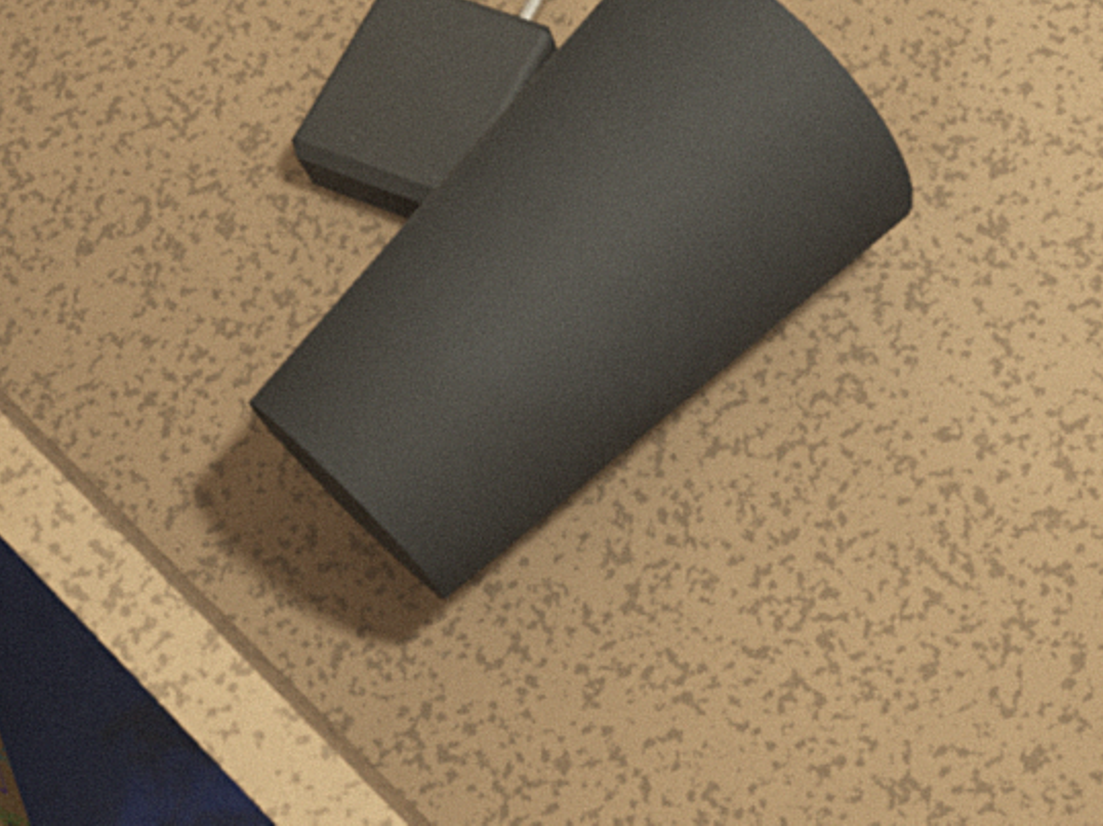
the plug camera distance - 452mm
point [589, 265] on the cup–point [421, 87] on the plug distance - 94mm
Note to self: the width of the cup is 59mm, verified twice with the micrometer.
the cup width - 59mm
